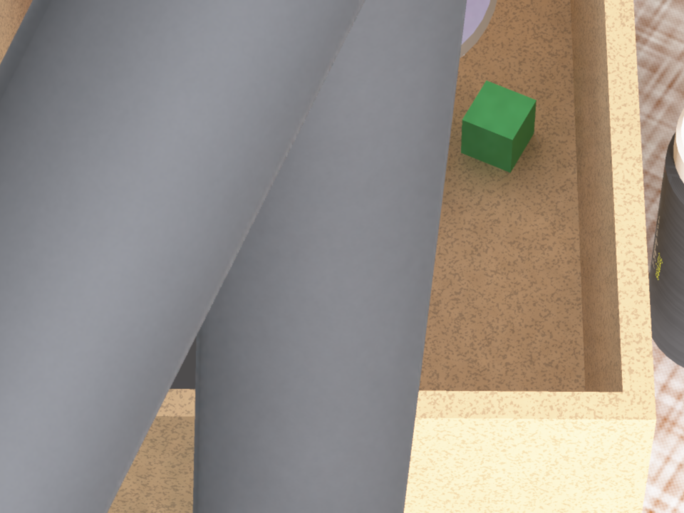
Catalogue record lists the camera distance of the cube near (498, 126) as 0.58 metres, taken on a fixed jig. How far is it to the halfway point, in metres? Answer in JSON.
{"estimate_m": 0.29}

